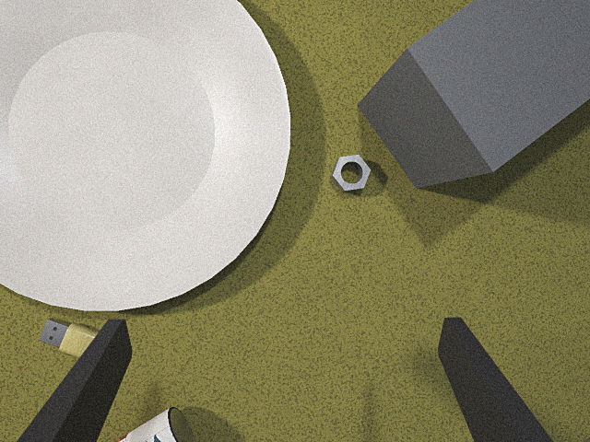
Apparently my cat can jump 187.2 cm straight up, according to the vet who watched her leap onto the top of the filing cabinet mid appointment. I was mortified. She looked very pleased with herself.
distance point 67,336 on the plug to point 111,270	4.3 cm
